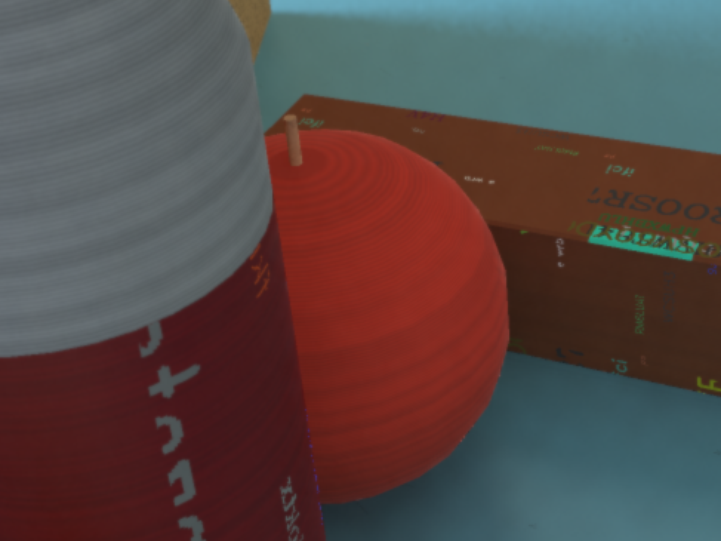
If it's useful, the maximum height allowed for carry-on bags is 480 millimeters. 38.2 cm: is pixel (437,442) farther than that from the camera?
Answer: no
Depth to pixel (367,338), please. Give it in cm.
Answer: 28 cm
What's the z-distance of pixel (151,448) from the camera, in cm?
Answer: 19.7 cm
